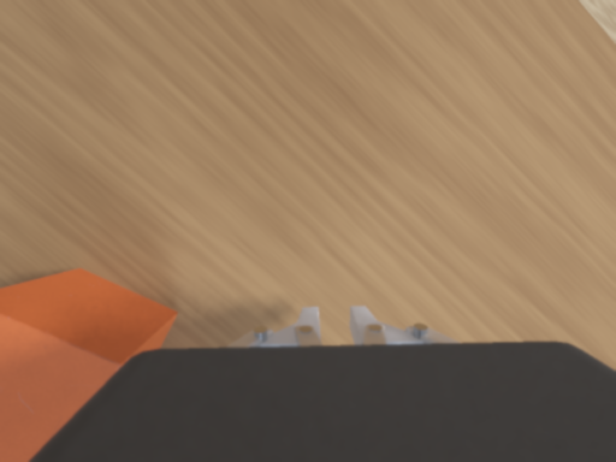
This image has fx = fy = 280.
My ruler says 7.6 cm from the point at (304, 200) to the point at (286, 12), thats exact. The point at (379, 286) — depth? 12.4 cm
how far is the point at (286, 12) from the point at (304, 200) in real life 7.6 cm
